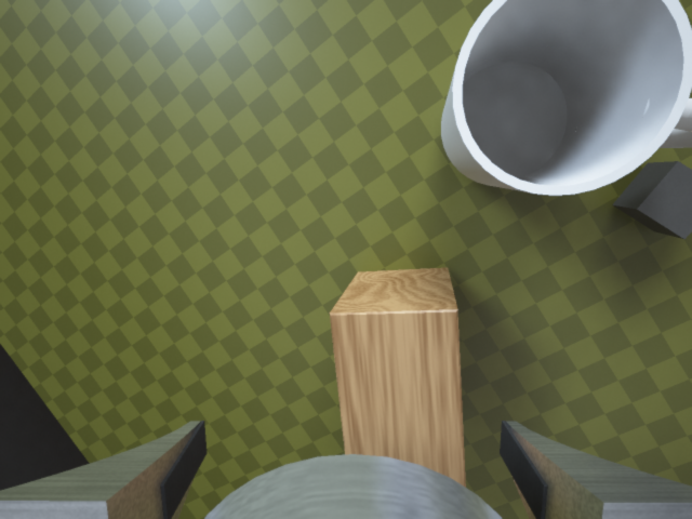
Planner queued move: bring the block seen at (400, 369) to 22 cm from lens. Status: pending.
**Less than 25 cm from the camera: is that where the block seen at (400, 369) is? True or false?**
True.

